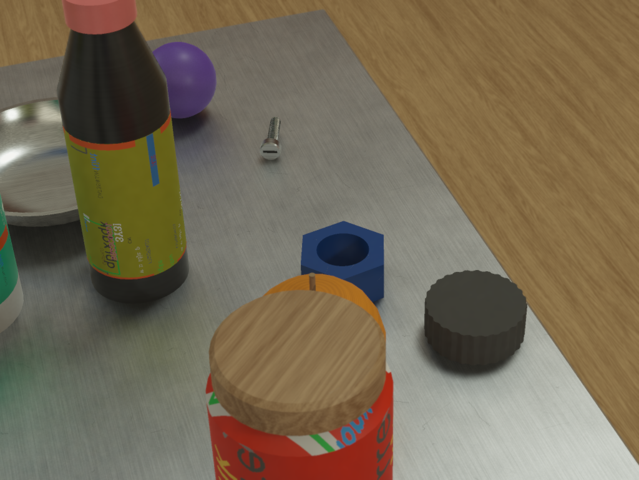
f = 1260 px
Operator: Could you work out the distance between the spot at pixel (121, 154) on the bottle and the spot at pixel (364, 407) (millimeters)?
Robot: Approximately 186 mm.
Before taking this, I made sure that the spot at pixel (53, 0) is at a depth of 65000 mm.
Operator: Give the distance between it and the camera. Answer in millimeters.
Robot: About 2520 mm, going by the photo. Is 65000 mm a typo?
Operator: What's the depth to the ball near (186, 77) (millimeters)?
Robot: Maybe 695 mm.
